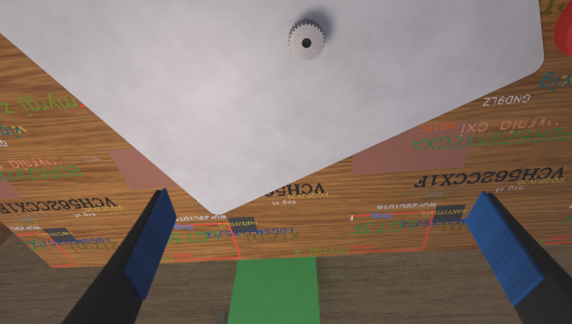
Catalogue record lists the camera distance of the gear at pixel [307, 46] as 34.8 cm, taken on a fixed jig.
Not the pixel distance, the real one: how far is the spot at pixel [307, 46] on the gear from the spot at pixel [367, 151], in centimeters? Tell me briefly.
It comes to 20.1 cm.

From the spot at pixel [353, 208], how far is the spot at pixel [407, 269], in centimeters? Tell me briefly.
Straight line: 188.9 cm.

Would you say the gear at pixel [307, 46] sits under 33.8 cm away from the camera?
No.

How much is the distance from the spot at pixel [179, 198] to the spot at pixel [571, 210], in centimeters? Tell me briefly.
It comes to 73 cm.

